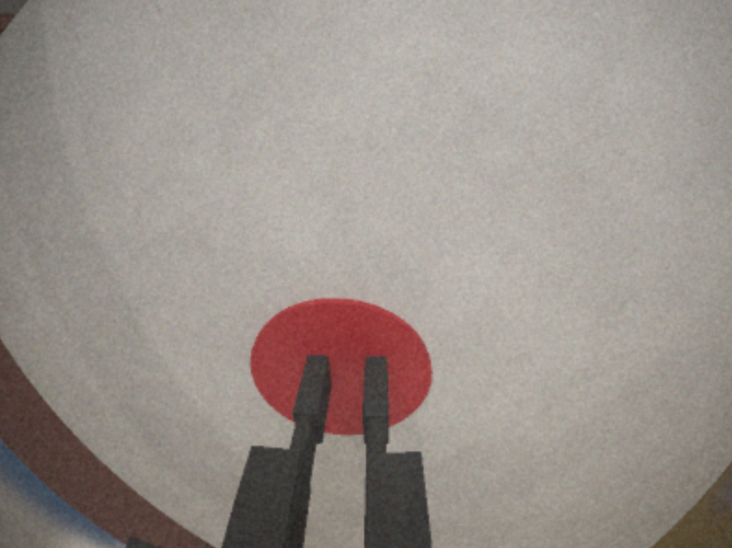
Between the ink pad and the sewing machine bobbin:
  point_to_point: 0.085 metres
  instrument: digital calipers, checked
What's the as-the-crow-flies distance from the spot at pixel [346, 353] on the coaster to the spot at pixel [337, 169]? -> roughly 0.08 metres
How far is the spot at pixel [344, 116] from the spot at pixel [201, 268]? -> It's about 0.087 metres.
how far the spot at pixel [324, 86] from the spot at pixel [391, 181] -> Roughly 0.042 metres.
